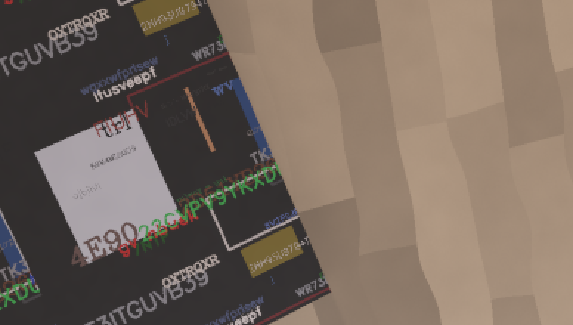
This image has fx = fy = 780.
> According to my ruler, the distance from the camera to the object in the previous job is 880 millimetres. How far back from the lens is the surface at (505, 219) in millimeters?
419 millimetres
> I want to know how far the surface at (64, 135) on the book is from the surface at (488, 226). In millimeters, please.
223 millimetres
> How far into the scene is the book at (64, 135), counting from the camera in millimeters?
335 millimetres
